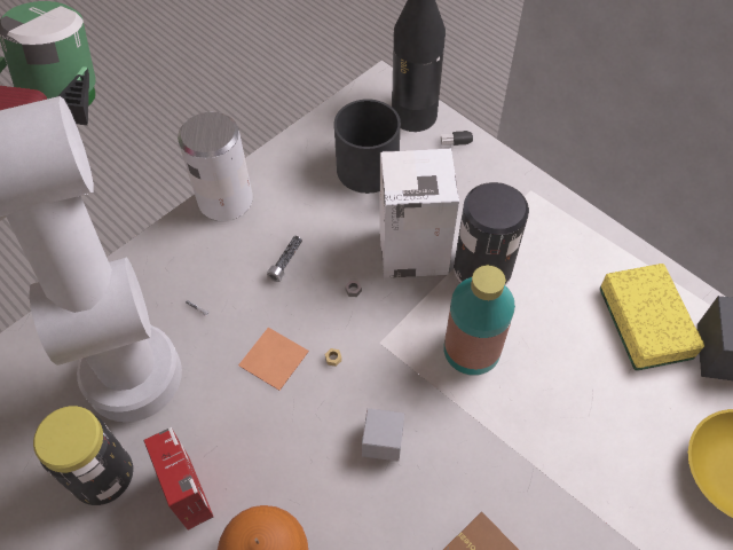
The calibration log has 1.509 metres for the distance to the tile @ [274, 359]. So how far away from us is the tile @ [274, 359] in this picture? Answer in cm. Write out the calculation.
Depth ≈ 150.9 cm (from the question)
So the depth is 150.9 cm.
